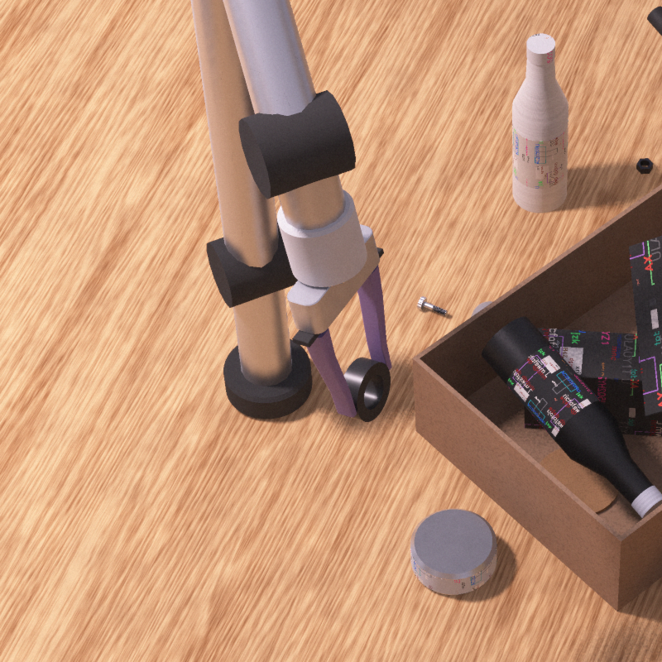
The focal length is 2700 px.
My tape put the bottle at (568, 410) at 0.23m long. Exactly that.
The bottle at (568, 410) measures 0.06m across.
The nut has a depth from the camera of 2.96m.
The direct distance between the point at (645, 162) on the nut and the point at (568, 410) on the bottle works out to 0.47m.
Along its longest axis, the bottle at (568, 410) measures 0.23m.
